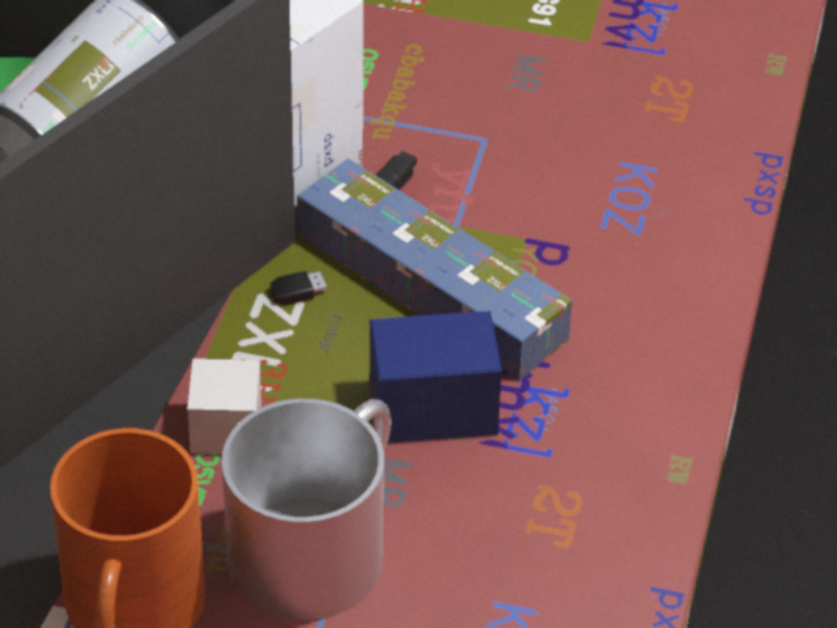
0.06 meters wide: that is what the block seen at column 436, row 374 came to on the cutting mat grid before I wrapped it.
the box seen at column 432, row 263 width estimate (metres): 0.04
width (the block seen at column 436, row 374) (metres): 0.06
